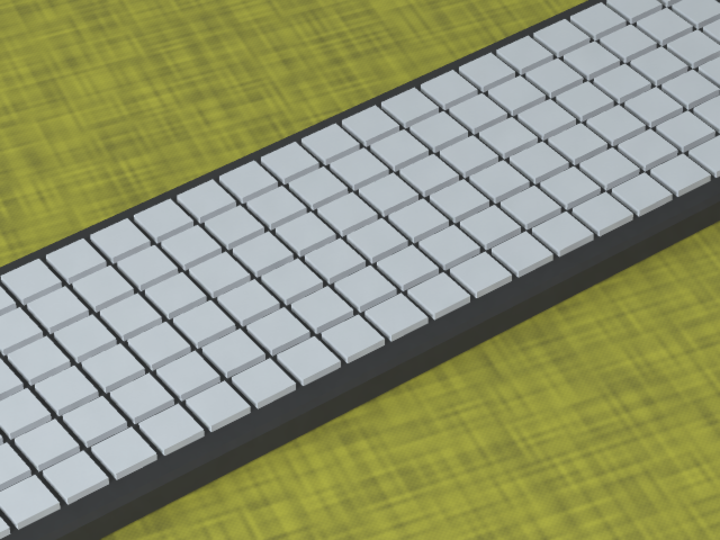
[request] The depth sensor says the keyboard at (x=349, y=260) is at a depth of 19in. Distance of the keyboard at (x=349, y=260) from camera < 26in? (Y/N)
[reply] Y
